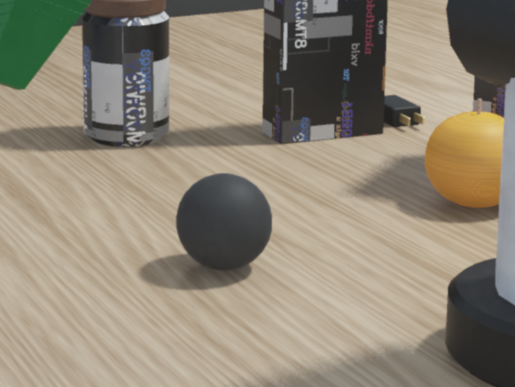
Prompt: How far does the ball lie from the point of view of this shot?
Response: roughly 76.7 centimeters

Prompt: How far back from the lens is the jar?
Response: roughly 102.9 centimeters

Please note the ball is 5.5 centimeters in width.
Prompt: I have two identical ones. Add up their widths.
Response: 11 centimeters

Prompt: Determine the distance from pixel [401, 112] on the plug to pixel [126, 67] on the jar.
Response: roughly 23.5 centimeters

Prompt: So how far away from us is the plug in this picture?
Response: roughly 108.9 centimeters

